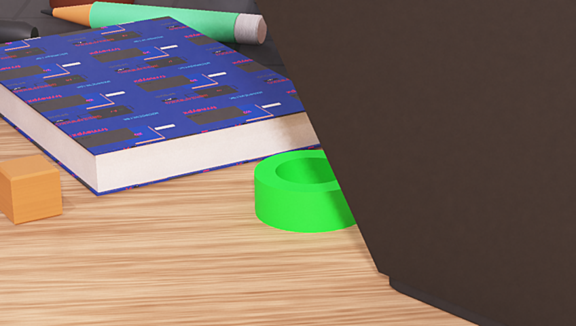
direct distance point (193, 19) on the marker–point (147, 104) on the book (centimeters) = 17.4
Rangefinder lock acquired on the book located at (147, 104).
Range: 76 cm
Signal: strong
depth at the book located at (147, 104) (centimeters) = 76
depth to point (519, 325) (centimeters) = 56.1
